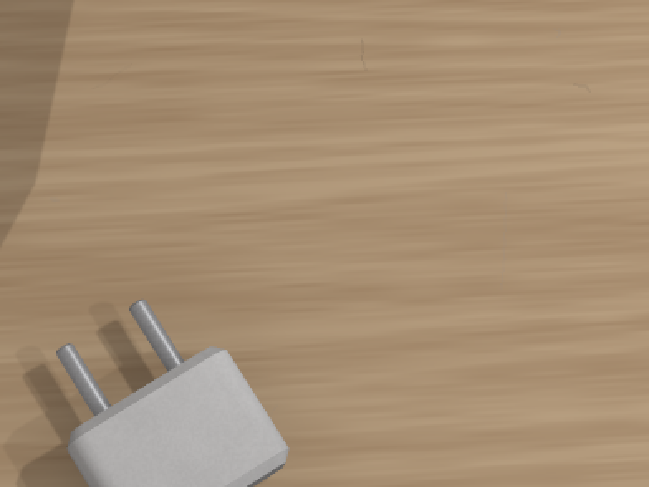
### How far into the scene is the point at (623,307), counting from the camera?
449 mm

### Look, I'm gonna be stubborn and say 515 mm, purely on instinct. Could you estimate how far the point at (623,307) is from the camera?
449 mm

